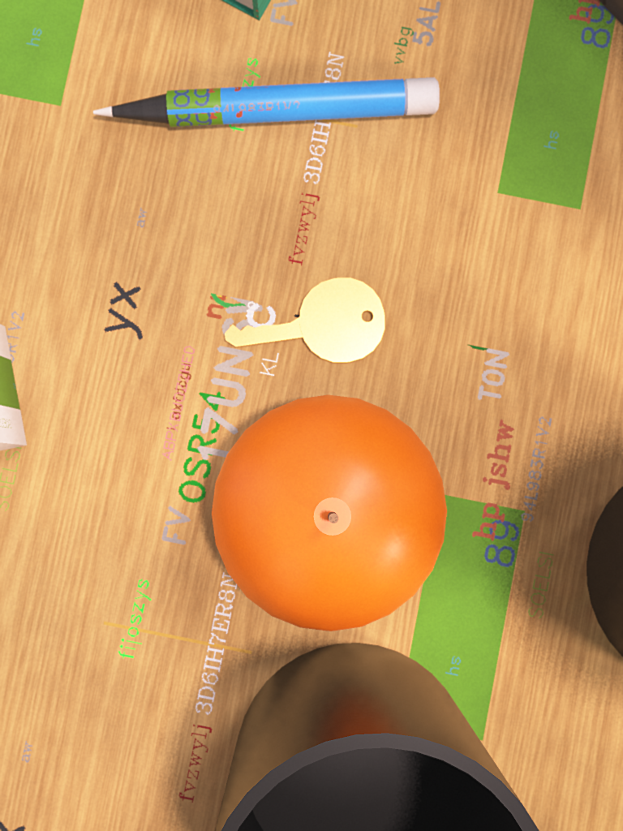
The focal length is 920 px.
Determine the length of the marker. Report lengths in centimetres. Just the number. 11.2
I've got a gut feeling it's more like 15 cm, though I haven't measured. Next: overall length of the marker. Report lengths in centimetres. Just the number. 11.2
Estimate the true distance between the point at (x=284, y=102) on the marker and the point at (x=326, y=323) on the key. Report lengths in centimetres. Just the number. 7.2
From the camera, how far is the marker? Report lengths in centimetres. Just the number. 29.7
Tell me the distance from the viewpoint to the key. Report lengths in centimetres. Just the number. 30
